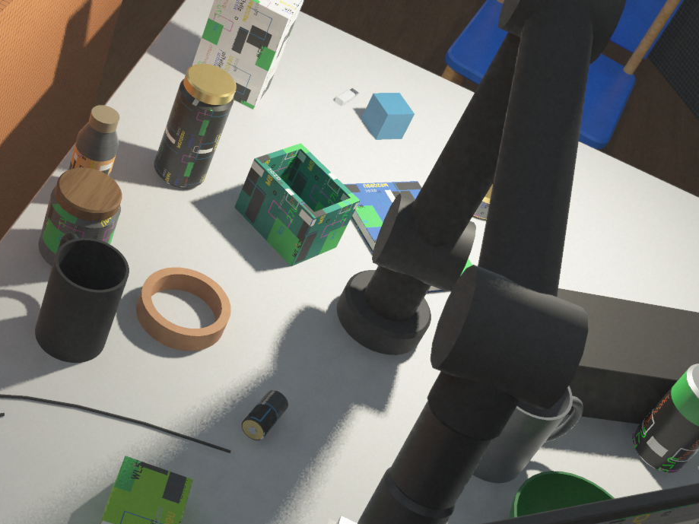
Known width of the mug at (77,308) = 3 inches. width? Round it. 3 inches
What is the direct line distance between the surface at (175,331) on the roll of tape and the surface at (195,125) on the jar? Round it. 11 inches
